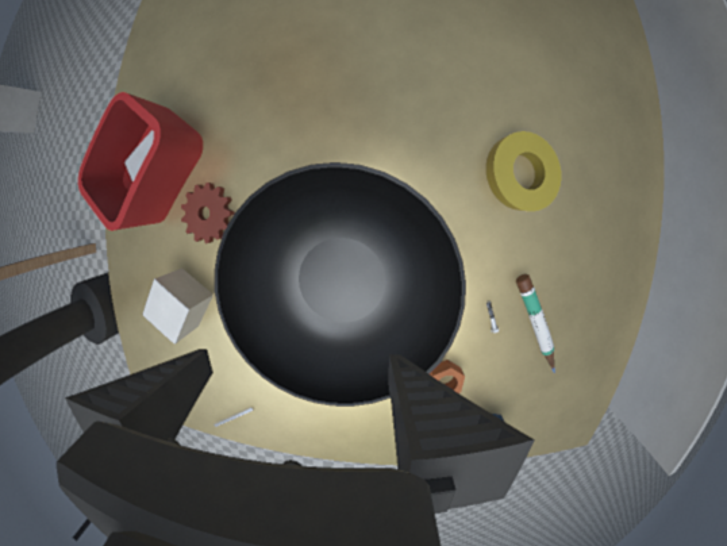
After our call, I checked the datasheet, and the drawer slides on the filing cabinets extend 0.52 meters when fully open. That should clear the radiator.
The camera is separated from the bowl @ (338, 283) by 0.249 meters.
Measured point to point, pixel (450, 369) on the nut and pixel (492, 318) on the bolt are 0.061 meters apart.
